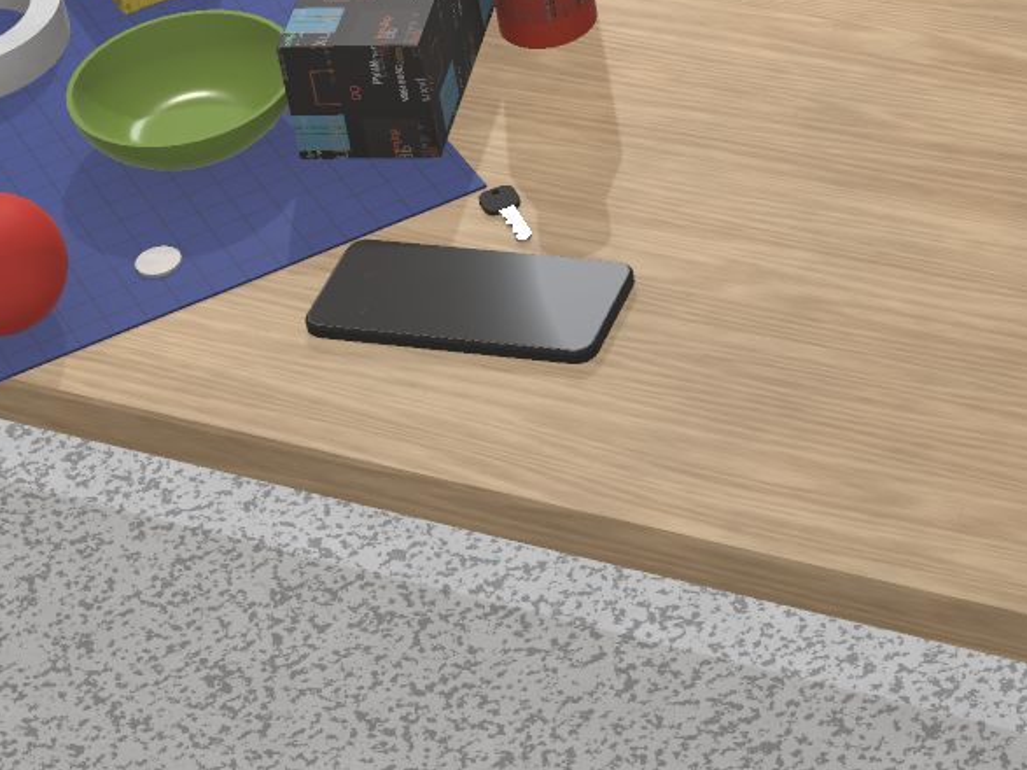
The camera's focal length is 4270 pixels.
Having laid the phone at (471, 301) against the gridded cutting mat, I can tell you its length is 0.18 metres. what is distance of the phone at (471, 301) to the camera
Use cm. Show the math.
Actual size ≈ 18.0 cm (given)
Opposite edges: (322, 287), (616, 314)
Apparent size = √((616 − 322)² + (314 − 287)²) = 295 px
Depth = focal length × actual size / apparent size = 4270 × 18.0 / 295 = 260.5 cm
